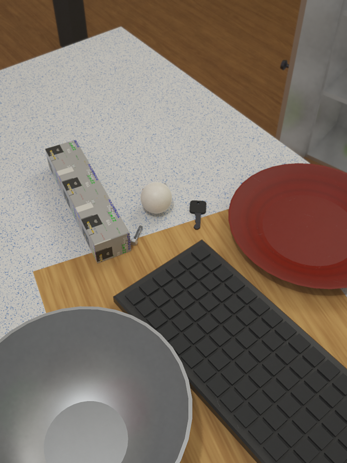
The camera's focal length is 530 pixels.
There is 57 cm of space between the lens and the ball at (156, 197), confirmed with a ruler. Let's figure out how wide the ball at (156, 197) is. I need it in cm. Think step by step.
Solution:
Distance: about 57.0 cm (from the question)
Opposite edges: (145, 186), (167, 208)
Size in pixels = sqrt((167 - 145)^2 + (208 - 186)^2) = 31 px
True size = distance * size in pixels / focal length = 57.0 * 31 / 530 = 3.3 cm
